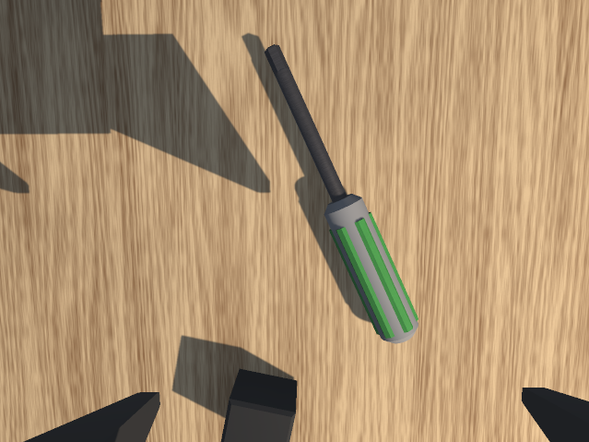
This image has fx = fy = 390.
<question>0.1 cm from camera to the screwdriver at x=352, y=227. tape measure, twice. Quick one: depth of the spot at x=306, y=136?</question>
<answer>~15.4 cm</answer>
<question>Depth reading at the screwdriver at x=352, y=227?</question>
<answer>Roughly 15.2 cm. The 0.1 cm figure must have the wrong number or unit.</answer>
